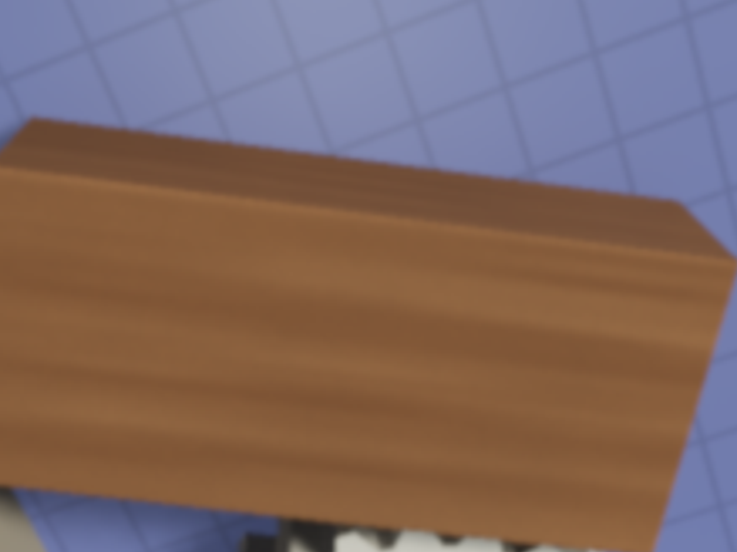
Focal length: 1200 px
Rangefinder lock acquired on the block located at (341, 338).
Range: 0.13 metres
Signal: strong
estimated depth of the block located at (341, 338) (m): 0.13
